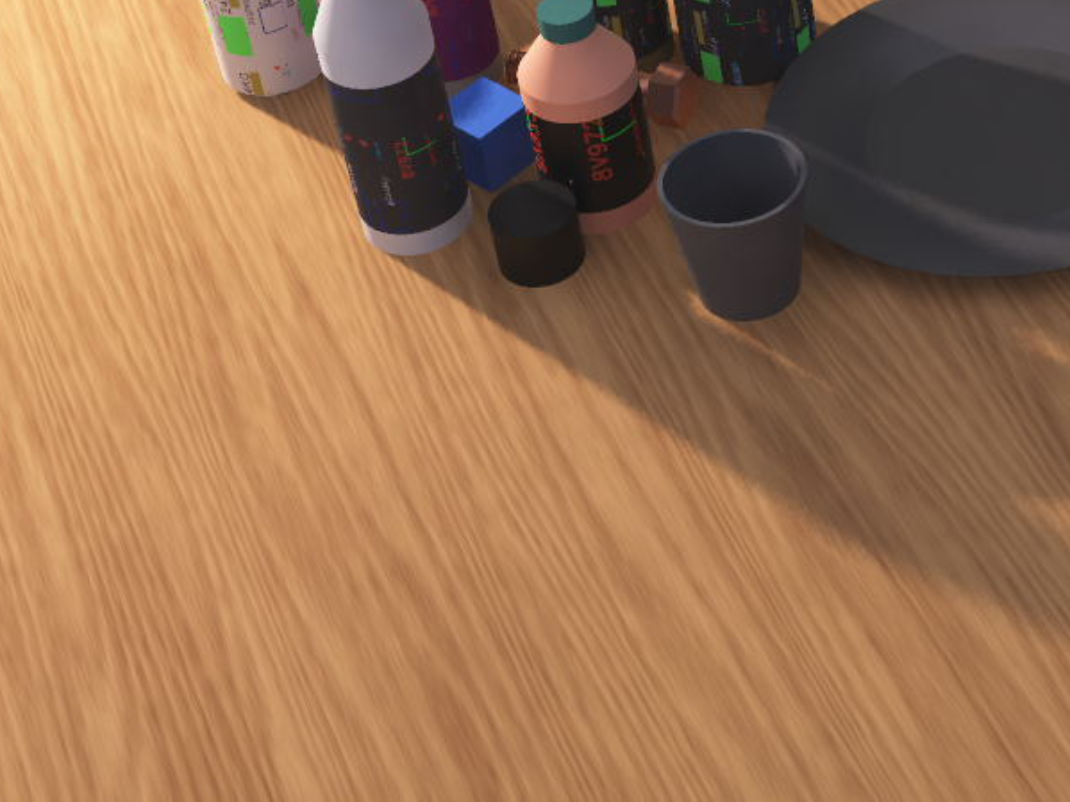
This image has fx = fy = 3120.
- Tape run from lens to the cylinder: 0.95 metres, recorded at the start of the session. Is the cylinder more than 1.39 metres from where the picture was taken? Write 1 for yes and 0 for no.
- 0
